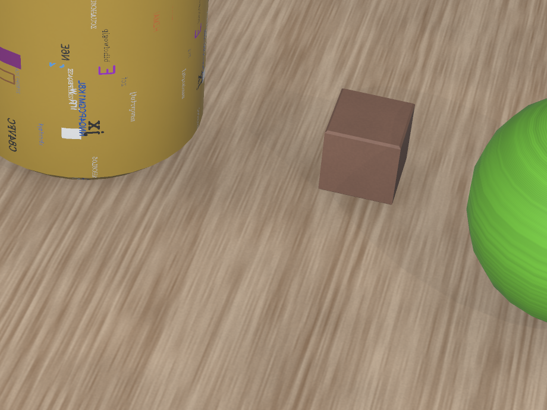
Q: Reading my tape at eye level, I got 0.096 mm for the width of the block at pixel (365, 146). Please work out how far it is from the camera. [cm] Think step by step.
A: 0.096 mm can't be right, so I'll go by the picture.
Actual size ≈ 2.7 cm
Endpoints: (324, 137), (406, 155)
Size in the image = √((406 − 324)² + (155 − 137)²) = 84 px
Focal length ≈ 1550 px
Depth = focal length × actual size ÷ size in the image = 1550 × 2.7 ÷ 84 = 49.8 cm
